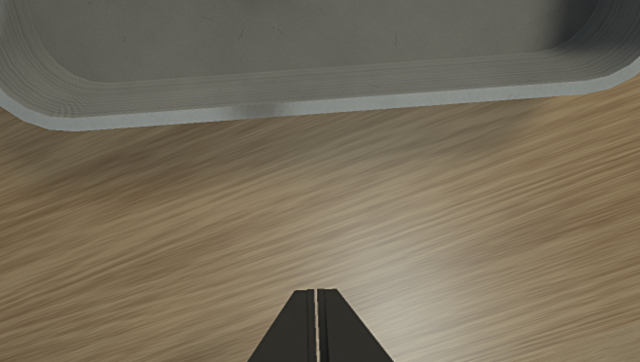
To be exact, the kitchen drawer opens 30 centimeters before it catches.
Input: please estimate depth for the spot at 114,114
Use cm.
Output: 16.2 centimeters.
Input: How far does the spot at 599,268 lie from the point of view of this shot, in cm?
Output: 25.9 centimeters.
